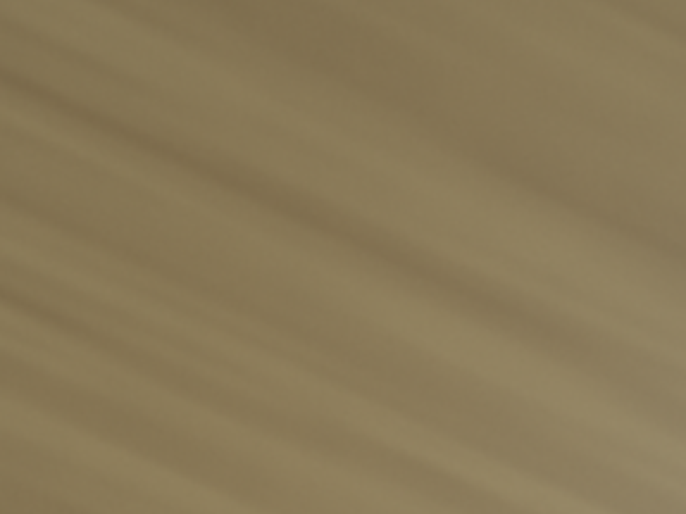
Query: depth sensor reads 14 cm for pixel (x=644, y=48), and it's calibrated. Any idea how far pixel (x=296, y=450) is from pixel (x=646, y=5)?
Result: ~7 cm.
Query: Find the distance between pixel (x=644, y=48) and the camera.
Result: 14 cm.
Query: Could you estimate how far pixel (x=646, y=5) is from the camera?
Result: ~14 cm.
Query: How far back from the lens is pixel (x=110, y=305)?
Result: ~14 cm.
